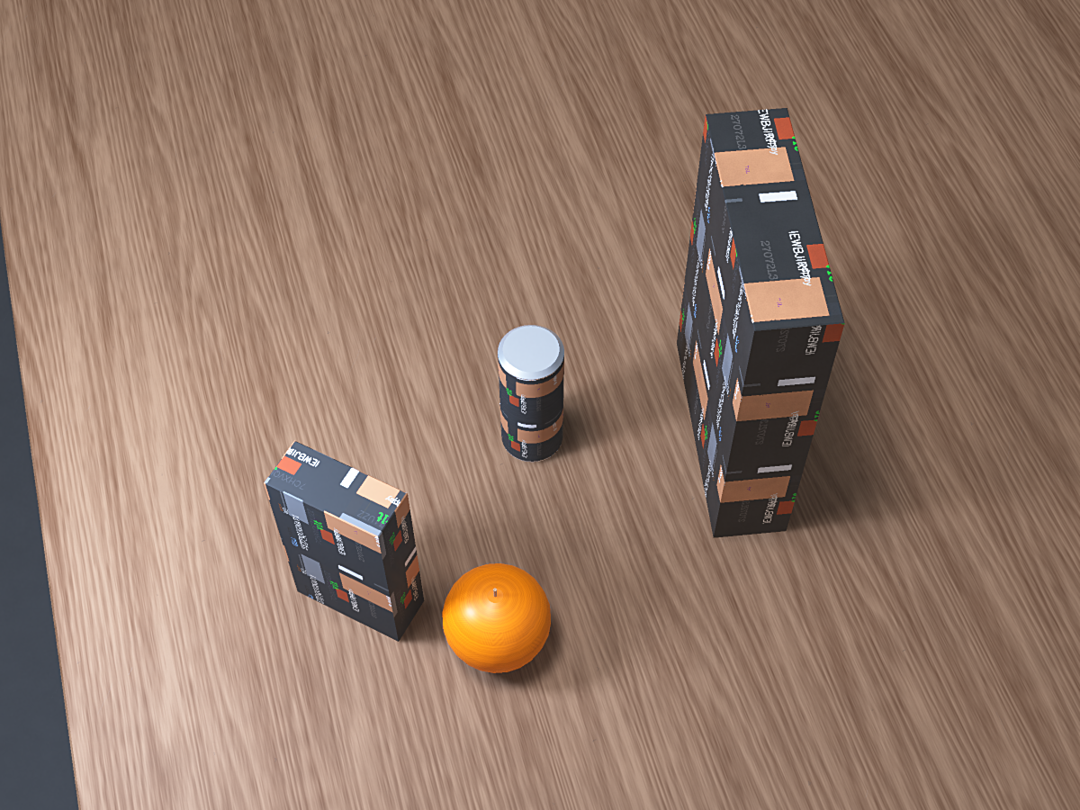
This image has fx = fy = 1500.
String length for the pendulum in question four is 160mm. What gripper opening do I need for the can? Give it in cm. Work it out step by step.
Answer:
Depth ≈ 121.1 cm
Edges: (499, 393), (562, 393)
Size in pixels = 562 − 499 = 63 px
Actual size = depth × size in pixels / focal length = 121.1 × 63 / 1500 = 5.1 cm
